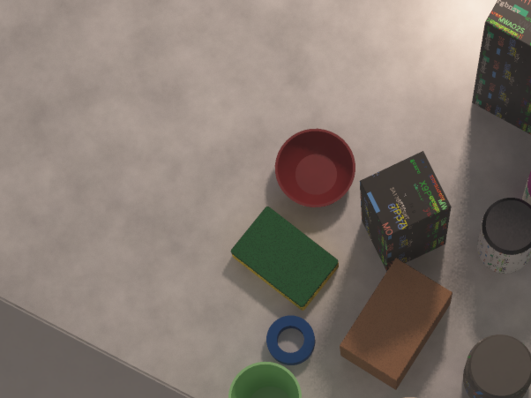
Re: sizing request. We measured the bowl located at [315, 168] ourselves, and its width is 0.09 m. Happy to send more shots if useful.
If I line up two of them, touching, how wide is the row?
0.18 m
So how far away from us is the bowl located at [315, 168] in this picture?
2.26 m
